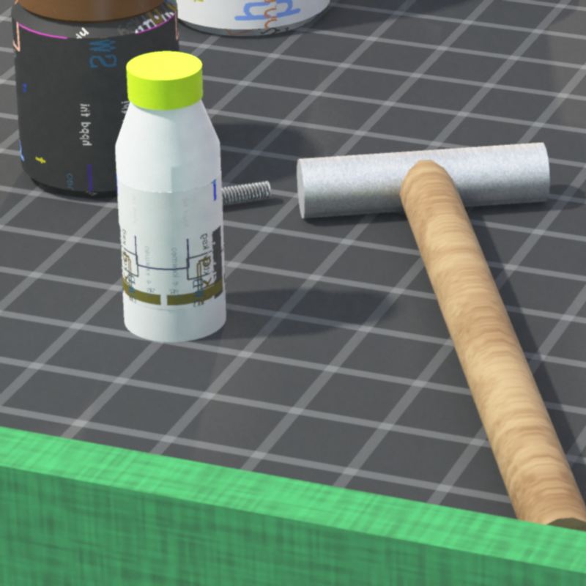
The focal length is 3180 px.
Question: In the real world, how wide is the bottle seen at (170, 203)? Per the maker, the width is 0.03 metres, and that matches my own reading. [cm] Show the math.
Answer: Physical size = 3.0 cm (as stated)
There's nothing to calculate: the width is 3.0 cm.
